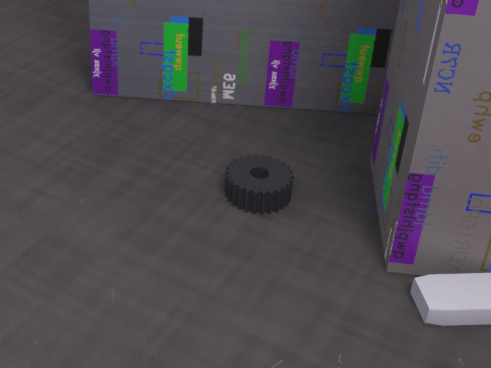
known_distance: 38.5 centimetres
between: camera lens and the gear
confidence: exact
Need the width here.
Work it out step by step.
Depth = 38.5 cm (your figure)
Opposite edges: (224, 181), (292, 187)
Apparent span = √((292 − 224)² + (187 − 181)²) = 68 px
Focal length ≈ 710 px
Physical span = depth × apparent span / focal length = 38.5 × 68 / 710 = 3.7 cm
